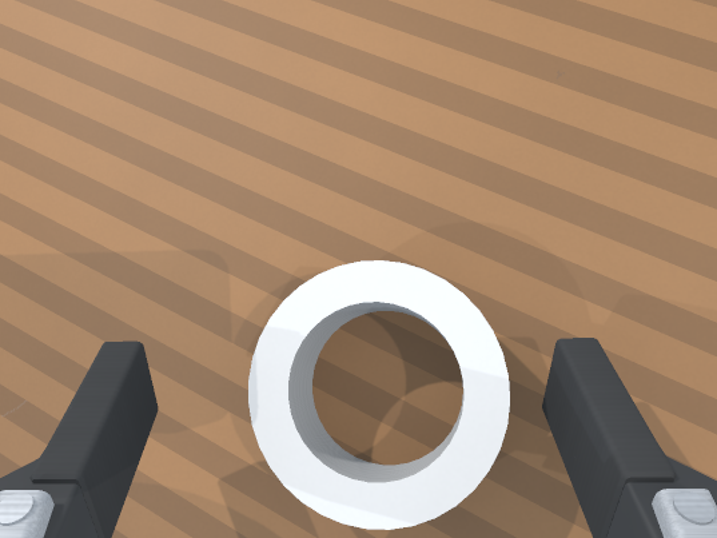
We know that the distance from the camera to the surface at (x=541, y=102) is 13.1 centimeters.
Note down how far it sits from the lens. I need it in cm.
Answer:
13.1 centimeters
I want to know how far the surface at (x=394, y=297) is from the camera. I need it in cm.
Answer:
approx. 11 centimeters
